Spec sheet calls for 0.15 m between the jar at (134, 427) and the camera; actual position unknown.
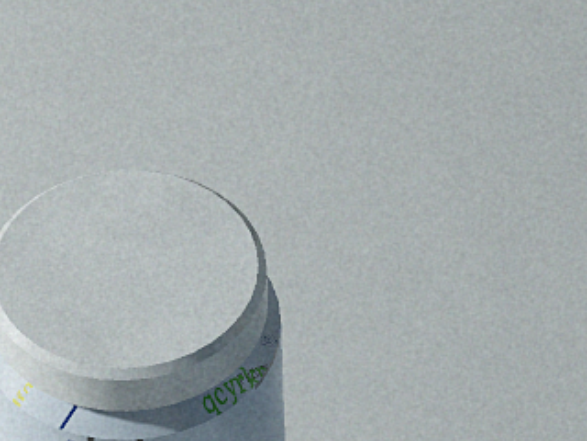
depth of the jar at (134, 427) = 1.48 m
